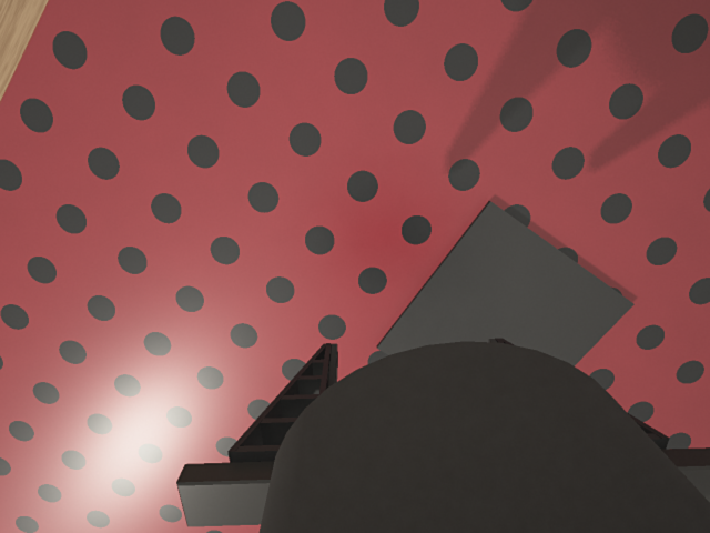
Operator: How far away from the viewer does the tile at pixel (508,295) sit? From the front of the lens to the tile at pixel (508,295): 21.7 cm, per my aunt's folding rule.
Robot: 21.7 cm
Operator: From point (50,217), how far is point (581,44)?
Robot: 27.1 cm
